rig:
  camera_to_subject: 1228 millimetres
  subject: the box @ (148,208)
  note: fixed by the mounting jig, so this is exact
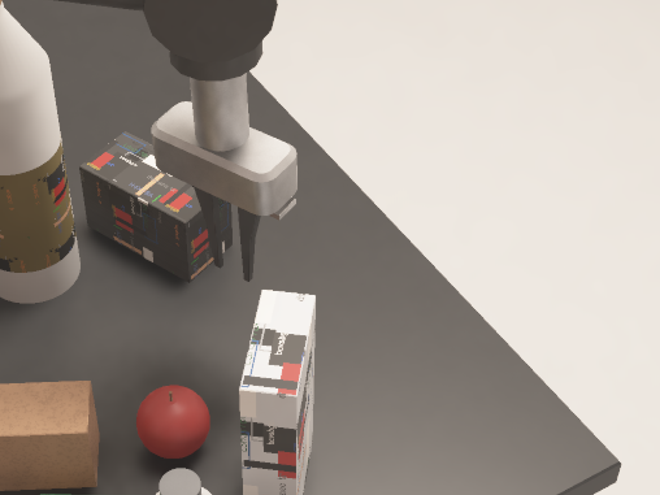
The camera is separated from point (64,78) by 1476 millimetres.
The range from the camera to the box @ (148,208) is 1228 millimetres.
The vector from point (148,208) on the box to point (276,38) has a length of 1596 millimetres.
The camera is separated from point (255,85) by 1475 millimetres.
